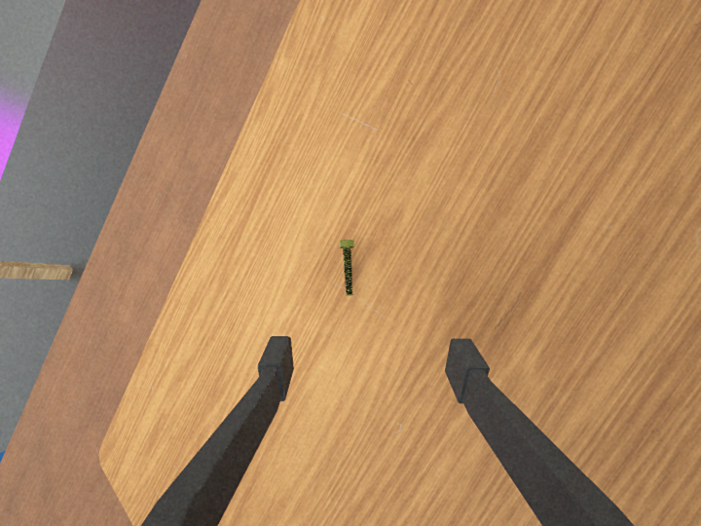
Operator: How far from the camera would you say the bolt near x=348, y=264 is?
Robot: ~17.6 cm
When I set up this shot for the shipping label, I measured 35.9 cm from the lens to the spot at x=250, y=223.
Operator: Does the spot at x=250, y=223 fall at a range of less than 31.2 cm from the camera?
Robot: no
